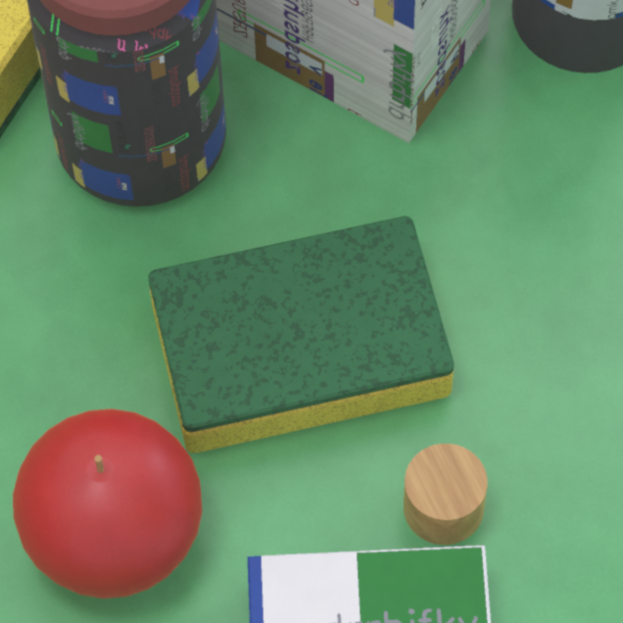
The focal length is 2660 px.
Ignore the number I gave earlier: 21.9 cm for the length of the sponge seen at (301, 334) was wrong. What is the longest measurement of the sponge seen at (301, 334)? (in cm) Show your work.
Depth: about 99.0 cm
Opposite edges: (166, 363), (436, 303)
Size in pixels = sqrt((436 - 166)^2 + (363 - 303)^2) = 277 px
True size = depth * size in pixels / focal length = 99.0 * 277 / 2660 = 10.3 cm
